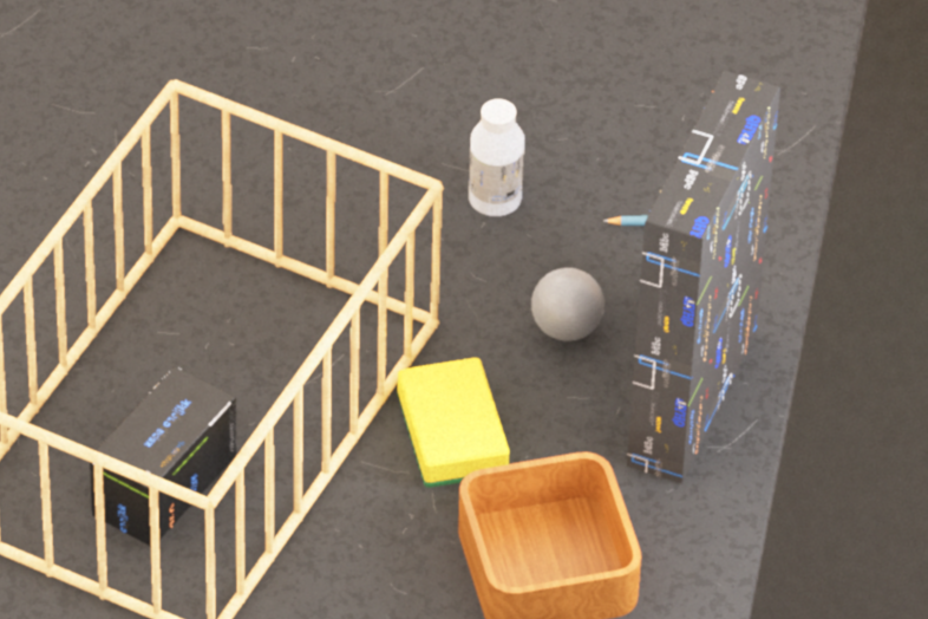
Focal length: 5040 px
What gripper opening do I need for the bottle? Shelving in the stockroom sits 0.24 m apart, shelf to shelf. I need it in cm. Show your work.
Distance from the camera: about 448.6 cm
Endpoints: (470, 156), (522, 158)
Span in the image = sqrt((522 - 470)^2 + (158 - 156)^2) = 52 px
Actual span = distance from the camera * span in the image / focal length = 448.6 * 52 / 5040 = 4.6 cm
